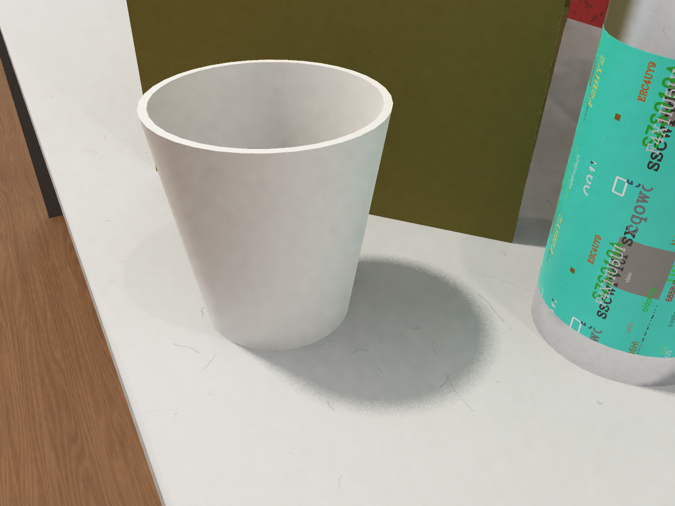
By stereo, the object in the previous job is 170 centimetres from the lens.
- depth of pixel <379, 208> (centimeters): 31.8
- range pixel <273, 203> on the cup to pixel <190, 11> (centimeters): 15.8
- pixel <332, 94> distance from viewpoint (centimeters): 24.2
